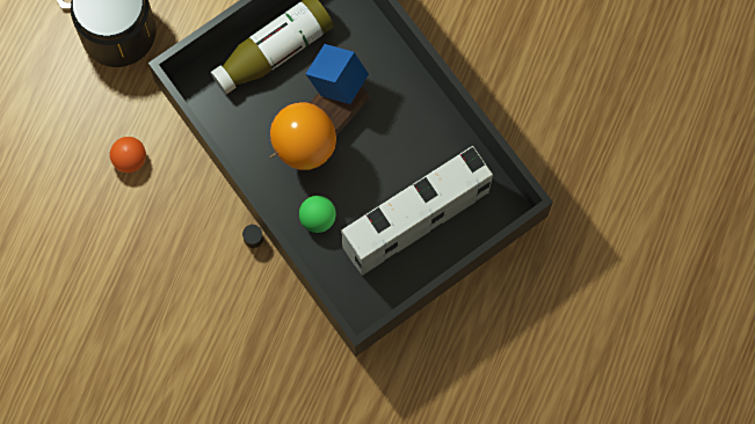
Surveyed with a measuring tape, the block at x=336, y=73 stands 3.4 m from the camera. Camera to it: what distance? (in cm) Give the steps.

Distance from the camera = 340.0 cm (as stated)
No estimate is needed, so the answer is 340.0 cm.
